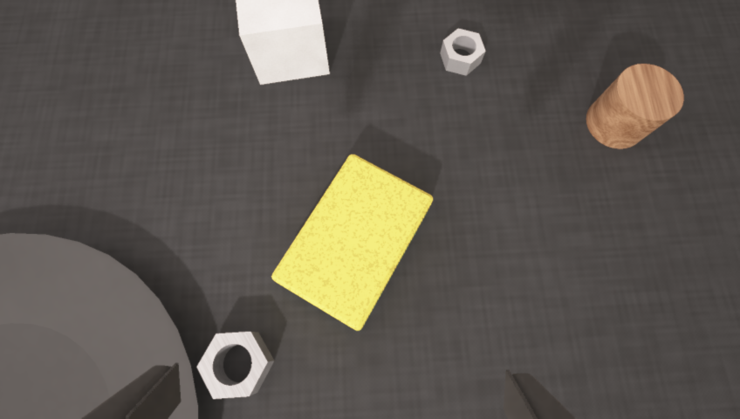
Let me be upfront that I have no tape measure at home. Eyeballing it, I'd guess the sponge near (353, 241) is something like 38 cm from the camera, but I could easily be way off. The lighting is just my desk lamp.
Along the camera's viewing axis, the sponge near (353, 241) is 23.1 cm out.
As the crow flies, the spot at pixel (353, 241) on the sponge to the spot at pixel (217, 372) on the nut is 10.1 cm.
